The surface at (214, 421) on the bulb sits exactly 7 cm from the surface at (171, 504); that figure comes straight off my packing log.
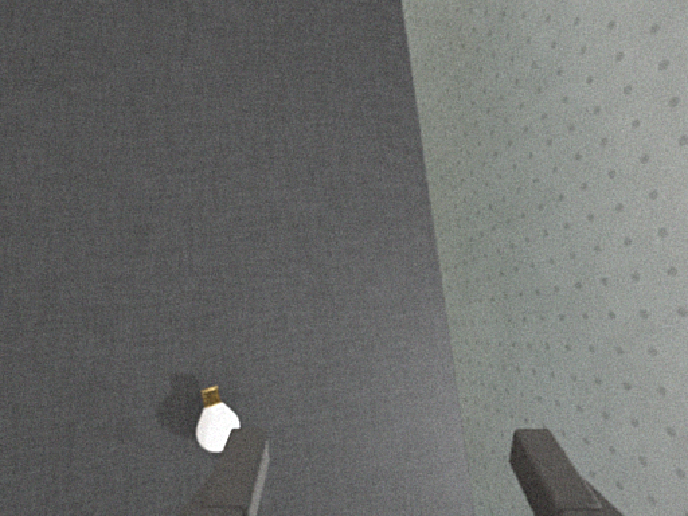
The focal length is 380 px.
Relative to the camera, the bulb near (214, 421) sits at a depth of 26 cm.
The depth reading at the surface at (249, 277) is 31 cm.
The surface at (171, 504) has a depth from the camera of 27 cm.
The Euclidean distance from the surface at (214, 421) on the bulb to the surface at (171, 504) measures 7 cm.
